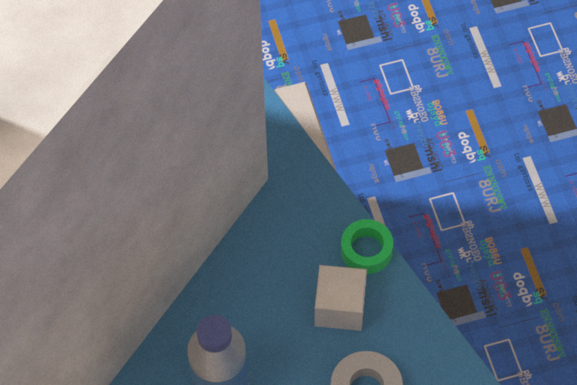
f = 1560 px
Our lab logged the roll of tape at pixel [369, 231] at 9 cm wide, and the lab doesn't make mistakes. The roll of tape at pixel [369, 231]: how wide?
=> 9 cm.
